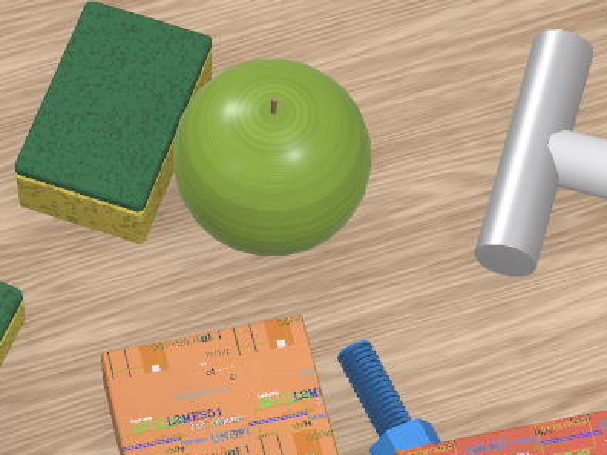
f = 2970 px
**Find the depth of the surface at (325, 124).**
~122.7 centimetres

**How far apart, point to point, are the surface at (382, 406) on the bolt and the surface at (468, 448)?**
~4.7 centimetres

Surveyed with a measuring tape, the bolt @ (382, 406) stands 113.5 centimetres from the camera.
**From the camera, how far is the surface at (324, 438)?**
~112 centimetres

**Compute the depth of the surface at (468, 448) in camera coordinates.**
~110.8 centimetres

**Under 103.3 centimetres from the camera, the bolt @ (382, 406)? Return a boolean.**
false

